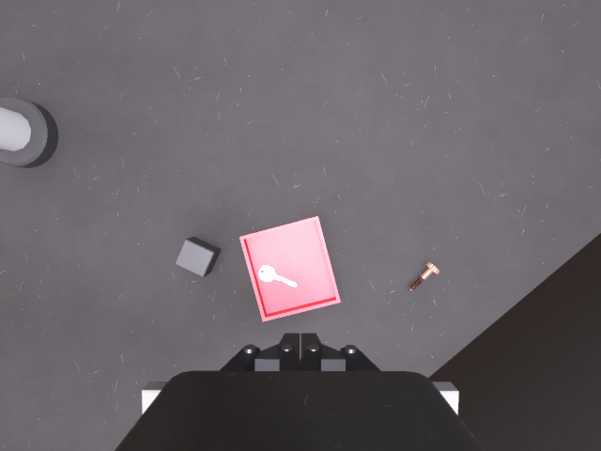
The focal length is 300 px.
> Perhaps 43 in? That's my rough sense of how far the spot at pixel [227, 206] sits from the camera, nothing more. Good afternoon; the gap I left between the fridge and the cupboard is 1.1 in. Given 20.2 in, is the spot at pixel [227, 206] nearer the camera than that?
yes
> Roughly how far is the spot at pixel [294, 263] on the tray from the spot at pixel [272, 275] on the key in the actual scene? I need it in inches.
approximately 1.3 in
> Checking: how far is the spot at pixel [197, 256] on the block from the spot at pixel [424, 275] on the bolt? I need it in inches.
approximately 11.6 in
